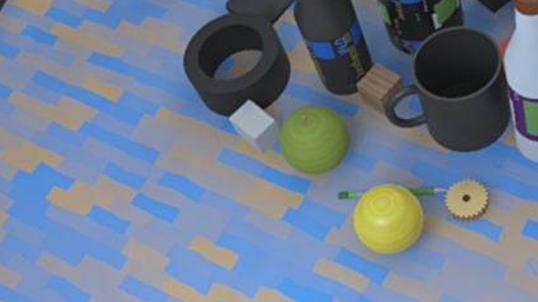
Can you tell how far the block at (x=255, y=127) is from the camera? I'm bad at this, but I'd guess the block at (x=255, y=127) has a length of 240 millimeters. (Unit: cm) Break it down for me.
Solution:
True span ≈ 5.2 cm
Edge pixels: (238, 109), (273, 143)
Apparent span = sqrt((273 - 238)^2 + (143 - 109)^2) = 49 px
Focal length ≈ 960 px
Depth = focal length * true span / apparent span = 960 * 5.2 / 49 = 101.9 cm
